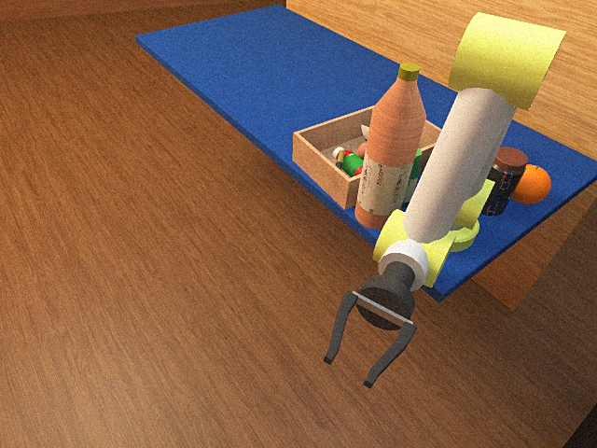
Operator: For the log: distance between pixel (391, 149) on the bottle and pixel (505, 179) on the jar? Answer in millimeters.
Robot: 259 mm or so.
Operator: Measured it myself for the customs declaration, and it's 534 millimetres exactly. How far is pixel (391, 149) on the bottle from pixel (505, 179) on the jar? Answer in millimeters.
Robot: 534 mm
